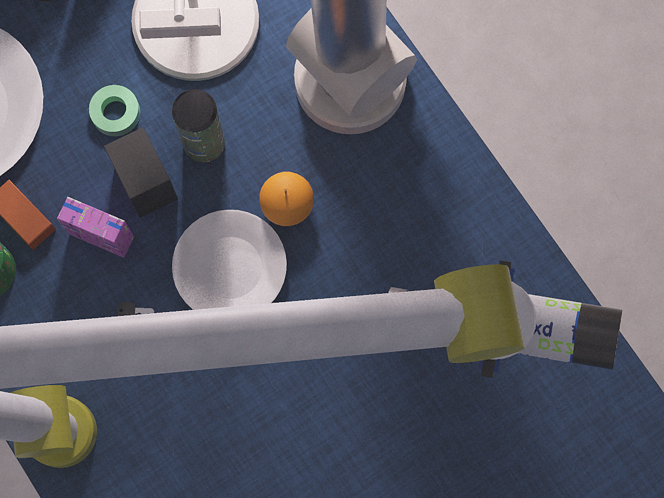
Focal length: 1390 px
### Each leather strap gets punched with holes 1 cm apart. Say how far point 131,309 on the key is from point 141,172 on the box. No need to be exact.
About 17 cm, straight-line.

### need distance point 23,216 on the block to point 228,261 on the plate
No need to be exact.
That's roughly 26 cm.

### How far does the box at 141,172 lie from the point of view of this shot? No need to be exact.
Depth: 166 cm.

